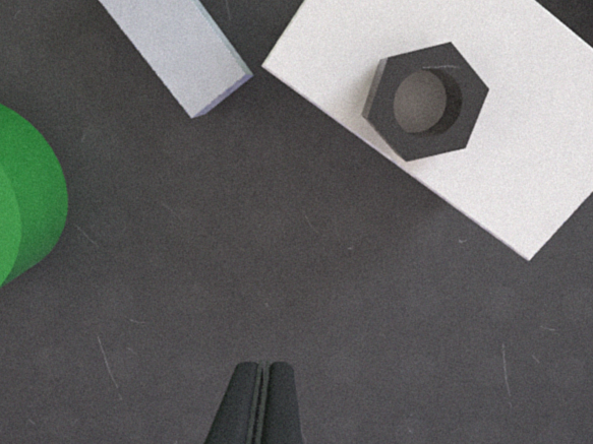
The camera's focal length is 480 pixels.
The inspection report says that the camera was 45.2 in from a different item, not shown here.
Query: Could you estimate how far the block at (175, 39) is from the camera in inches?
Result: Approx. 8.6 in
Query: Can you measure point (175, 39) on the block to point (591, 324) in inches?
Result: Approx. 11.1 in
